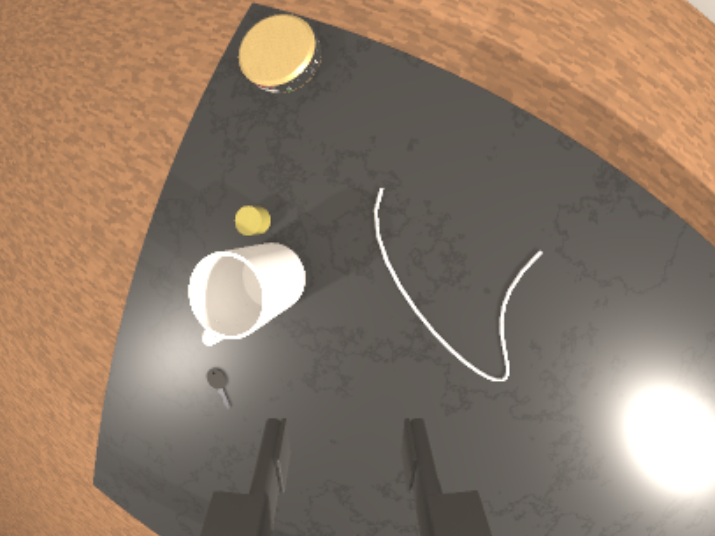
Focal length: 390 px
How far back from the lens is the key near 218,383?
About 447 mm from the camera.
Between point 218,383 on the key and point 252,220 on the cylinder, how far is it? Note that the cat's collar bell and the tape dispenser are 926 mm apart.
My estimate is 208 mm.
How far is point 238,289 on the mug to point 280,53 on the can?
I'd say 251 mm.
